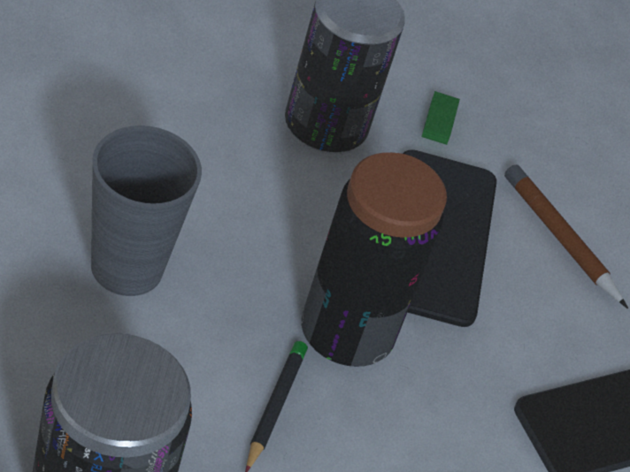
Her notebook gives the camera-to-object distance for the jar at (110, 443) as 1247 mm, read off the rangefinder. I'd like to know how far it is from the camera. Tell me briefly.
The distance between the lens and the jar at (110, 443) is 1247 mm.
